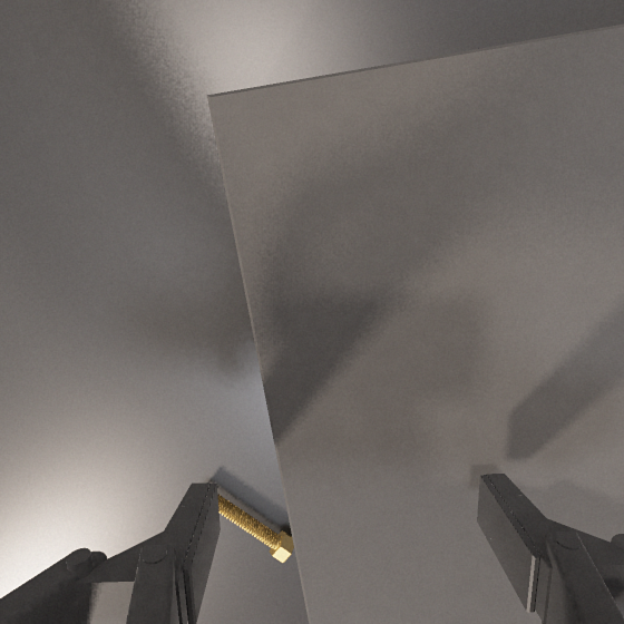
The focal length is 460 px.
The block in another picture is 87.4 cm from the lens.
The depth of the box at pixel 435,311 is 11.9 cm.
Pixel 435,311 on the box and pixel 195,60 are 11.1 cm apart.
